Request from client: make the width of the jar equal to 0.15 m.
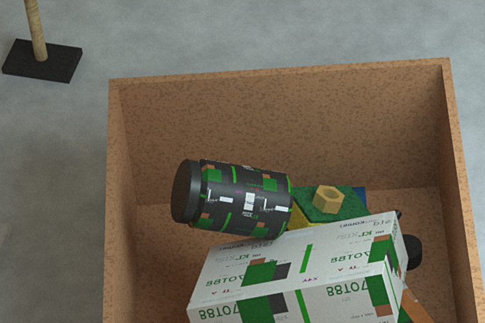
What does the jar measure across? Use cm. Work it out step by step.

Depth ≈ 210.9 cm
Opposite edges: (226, 232), (237, 164)
Size in pixels = sqrt((237 - 226)^2 + (232 - 164)^2) = 69 px
Focal length ≈ 1890 px
True size = depth * size in pixels / focal length = 210.9 * 69 / 1890 = 7.7 cm
